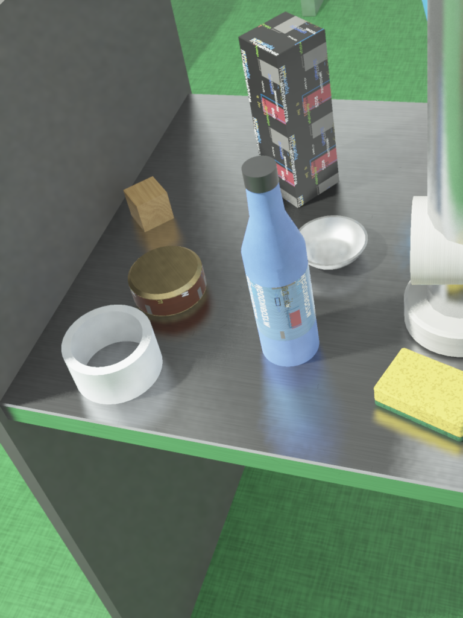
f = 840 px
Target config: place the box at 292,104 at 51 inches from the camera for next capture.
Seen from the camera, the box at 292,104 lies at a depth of 36.4 inches.
